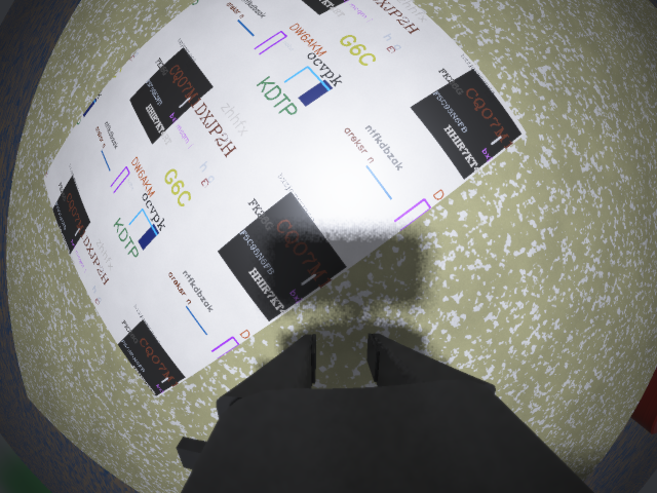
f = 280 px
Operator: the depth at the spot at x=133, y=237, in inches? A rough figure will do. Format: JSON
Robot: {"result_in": 6}
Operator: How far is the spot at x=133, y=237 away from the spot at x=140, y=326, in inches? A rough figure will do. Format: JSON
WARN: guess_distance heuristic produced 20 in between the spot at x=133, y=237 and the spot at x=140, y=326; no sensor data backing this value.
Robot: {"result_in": 2}
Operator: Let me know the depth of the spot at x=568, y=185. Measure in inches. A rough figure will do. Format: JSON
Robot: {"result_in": 5}
